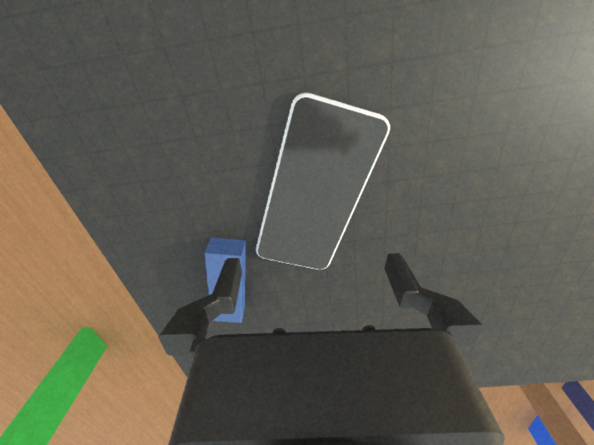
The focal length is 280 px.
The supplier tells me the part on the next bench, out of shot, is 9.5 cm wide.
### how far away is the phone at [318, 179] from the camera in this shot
23.4 cm

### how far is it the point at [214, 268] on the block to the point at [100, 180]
12.5 cm

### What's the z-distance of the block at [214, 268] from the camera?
26.6 cm

